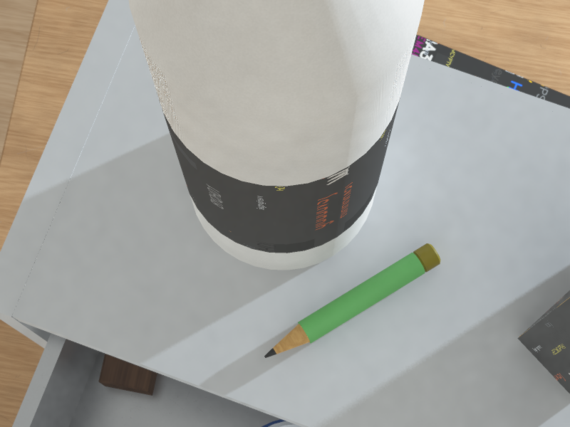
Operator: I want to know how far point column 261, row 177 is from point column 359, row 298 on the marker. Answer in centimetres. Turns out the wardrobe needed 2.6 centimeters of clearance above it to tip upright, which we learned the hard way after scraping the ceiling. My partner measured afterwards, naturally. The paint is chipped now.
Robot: 16 centimeters.
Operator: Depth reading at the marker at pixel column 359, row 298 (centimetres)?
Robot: 57.1 centimeters.
